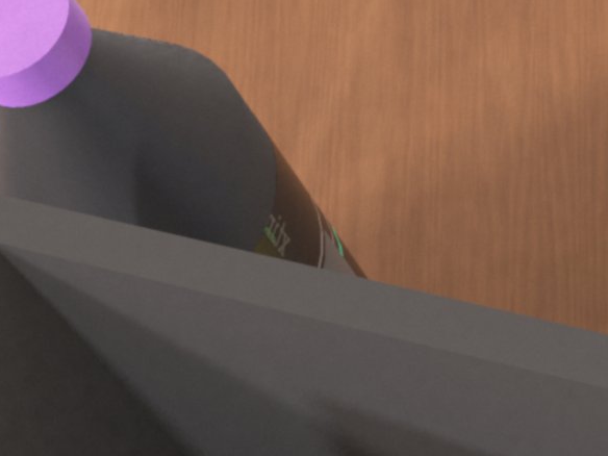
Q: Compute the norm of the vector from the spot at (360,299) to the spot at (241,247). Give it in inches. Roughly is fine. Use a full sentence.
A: The direct distance between the spot at (360,299) and the spot at (241,247) works out to 5 inches.
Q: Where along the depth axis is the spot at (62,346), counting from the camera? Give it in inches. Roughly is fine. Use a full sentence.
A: Along the camera's viewing axis, the spot at (62,346) is 26 inches out.
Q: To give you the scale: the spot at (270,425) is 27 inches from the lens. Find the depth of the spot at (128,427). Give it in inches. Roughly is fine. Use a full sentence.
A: Seen from the camera, the spot at (128,427) lies at a depth of 28 inches.
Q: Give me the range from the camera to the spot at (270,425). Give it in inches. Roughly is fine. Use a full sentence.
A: The camera is separated from the spot at (270,425) by 27 inches.
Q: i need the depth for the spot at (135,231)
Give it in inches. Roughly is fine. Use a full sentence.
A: The distance from the camera to the spot at (135,231) is 25 inches.
